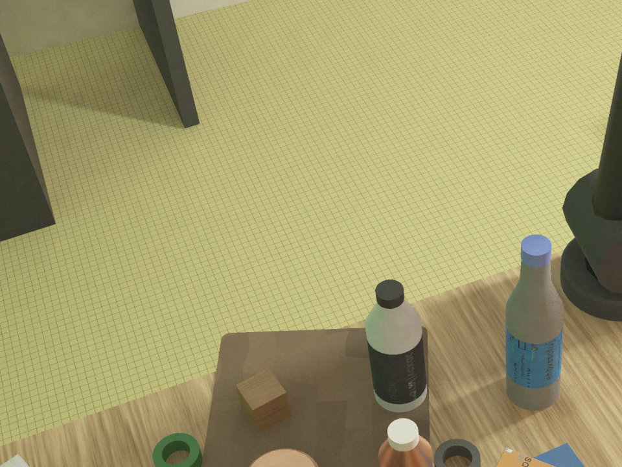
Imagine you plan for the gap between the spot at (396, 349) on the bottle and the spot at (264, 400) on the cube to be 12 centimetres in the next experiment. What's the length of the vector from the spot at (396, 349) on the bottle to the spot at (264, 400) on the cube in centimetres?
16.7
